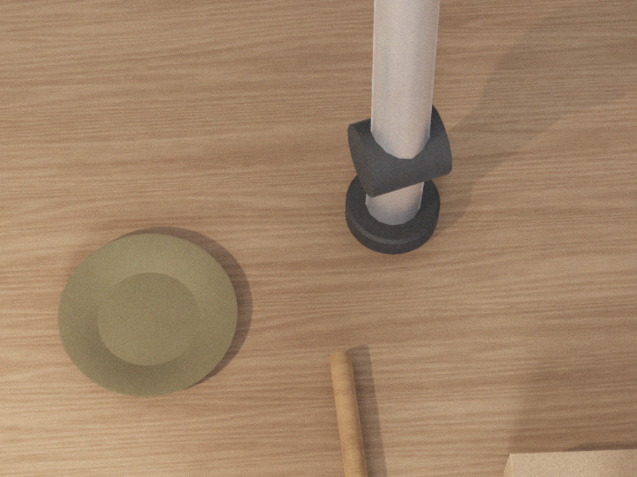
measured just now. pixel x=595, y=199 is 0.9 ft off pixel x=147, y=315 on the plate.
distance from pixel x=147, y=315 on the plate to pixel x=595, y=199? 0.9 ft
